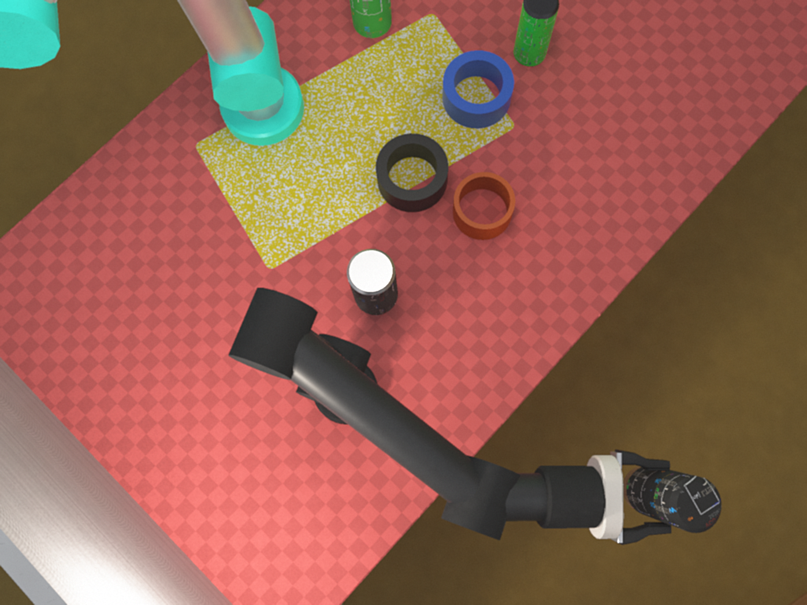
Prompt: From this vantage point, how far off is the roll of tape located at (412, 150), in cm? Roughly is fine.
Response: 118

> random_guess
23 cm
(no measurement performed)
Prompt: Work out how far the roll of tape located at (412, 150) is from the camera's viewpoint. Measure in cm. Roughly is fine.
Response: 118

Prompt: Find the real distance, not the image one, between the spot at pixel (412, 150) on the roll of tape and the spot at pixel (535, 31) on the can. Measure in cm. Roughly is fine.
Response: 25

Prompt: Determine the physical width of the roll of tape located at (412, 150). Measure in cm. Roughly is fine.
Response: 11

